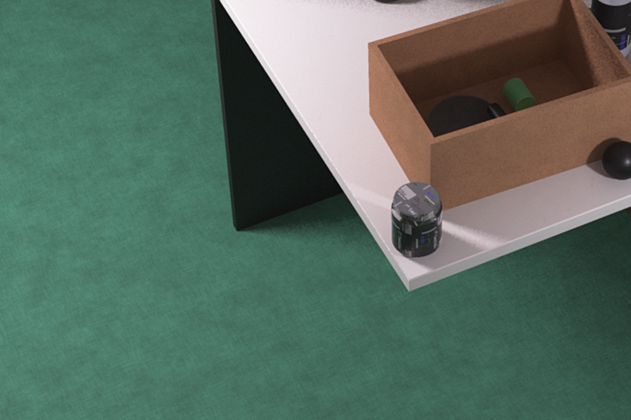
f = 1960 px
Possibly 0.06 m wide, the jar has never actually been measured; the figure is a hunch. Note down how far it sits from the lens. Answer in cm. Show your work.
True size: about 8.0 cm
Edge pixels: (391, 219), (441, 219)
Apparent size = 441 - 391 = 50 px
Distance = focal length * true size / apparent size = 1960 * 8.0 / 50 = 313.6 cm
